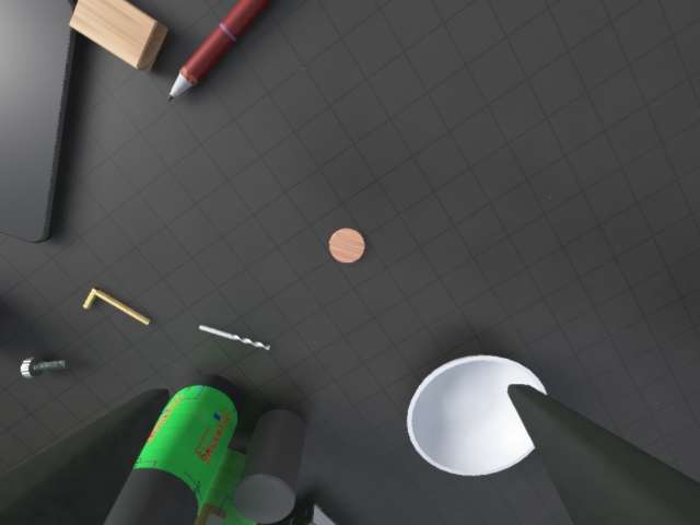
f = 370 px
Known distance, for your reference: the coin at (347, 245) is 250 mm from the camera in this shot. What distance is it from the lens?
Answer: 250 mm.
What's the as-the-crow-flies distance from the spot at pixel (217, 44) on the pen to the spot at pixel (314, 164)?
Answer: Straight line: 84 mm.
